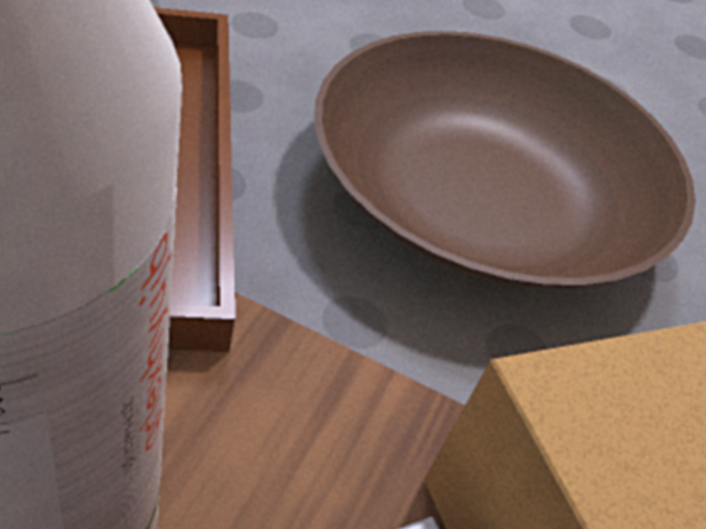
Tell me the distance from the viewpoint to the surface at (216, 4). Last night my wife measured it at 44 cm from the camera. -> 44 cm
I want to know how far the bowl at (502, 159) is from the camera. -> 38.9 cm
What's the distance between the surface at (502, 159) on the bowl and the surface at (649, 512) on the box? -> 21.8 cm
